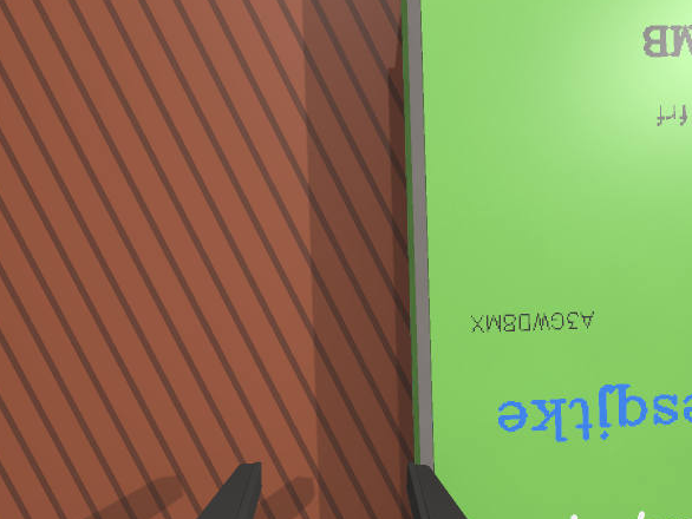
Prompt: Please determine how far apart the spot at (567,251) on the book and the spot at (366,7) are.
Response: 3.2 inches

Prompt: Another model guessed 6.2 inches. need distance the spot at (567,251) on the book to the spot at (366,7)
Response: 3.2 inches

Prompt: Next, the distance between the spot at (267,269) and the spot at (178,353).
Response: 1.3 inches

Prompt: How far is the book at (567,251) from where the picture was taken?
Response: 3.7 inches

